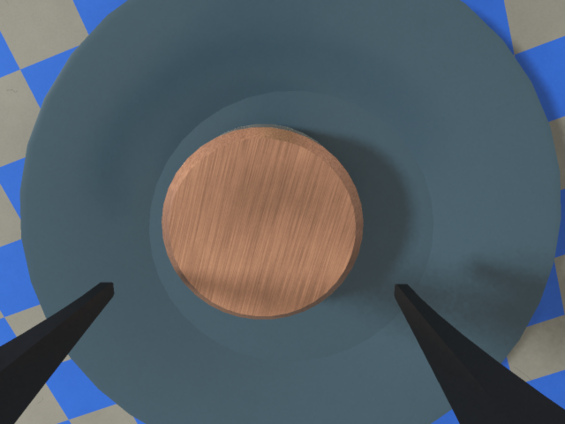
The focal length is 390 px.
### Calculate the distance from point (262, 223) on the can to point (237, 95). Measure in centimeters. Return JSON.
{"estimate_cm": 6.2}

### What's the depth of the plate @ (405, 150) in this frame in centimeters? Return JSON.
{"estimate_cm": 18.9}

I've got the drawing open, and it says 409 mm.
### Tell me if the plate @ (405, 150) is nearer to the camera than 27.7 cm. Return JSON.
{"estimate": false}

